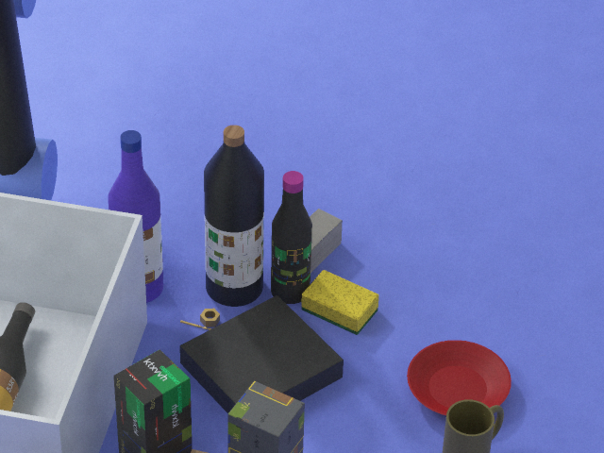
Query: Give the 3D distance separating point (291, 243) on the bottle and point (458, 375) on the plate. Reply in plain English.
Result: A string stretched from point (291, 243) on the bottle to point (458, 375) on the plate would measure 1 foot.
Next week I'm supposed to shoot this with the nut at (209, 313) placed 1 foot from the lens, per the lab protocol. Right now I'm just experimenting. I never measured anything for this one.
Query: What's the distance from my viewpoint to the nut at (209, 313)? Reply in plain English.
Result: Seen from the camera, the nut at (209, 313) lies at a depth of 9.3 feet.
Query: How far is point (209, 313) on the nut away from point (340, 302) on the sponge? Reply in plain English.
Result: Taking depth into account, point (209, 313) on the nut and point (340, 302) on the sponge are 0.6 feet apart.
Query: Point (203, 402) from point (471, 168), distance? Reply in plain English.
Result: The Euclidean distance from point (203, 402) to point (471, 168) measures 2.2 feet.
